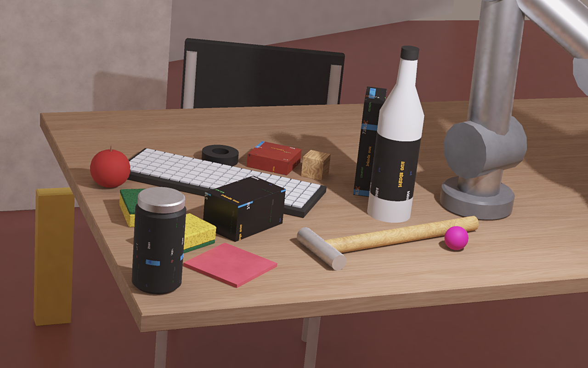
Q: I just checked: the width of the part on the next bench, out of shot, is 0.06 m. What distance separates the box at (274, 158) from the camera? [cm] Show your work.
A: True size: about 9.7 cm
Edges: (248, 152), (298, 163)
Apparent size = sqrt((298 - 248)^2 + (163 - 152)^2) = 51 px
Focal length: about 1280 px
Distance = focal length * true size / apparent size = 1280 * 9.7 / 51 = 243.5 cm
